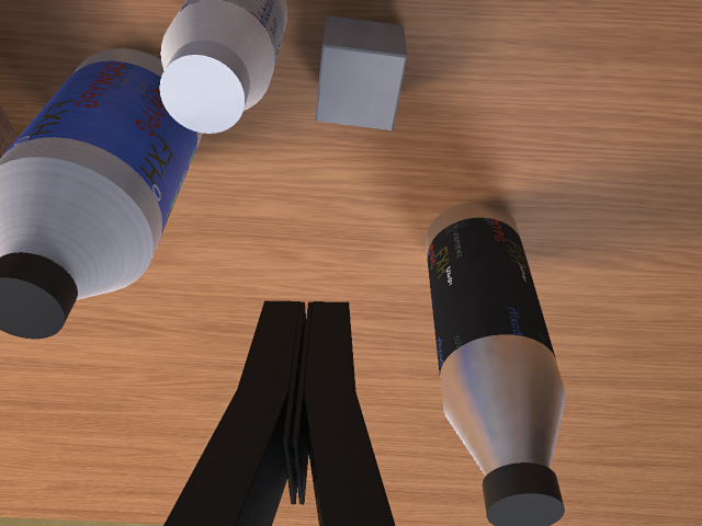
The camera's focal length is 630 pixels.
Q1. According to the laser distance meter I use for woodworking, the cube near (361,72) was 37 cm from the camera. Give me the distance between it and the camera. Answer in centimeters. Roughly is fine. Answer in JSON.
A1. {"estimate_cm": 37}

